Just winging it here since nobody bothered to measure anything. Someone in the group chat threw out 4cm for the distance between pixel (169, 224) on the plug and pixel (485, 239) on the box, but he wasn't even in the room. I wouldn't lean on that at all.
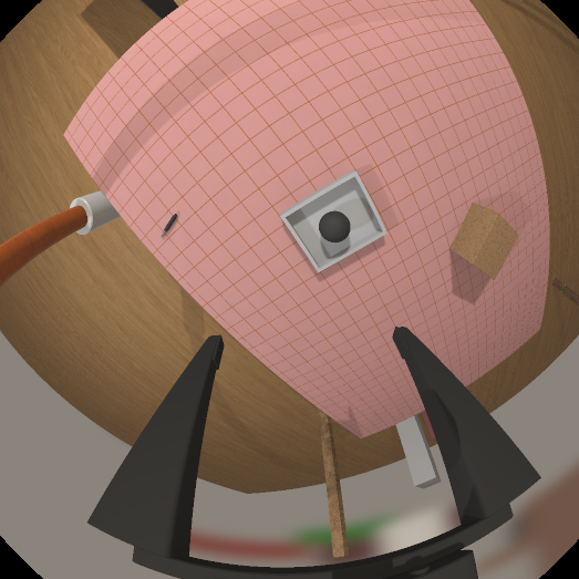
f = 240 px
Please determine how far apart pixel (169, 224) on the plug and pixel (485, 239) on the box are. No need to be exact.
approx. 63cm
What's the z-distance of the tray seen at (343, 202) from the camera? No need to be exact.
approx. 41cm
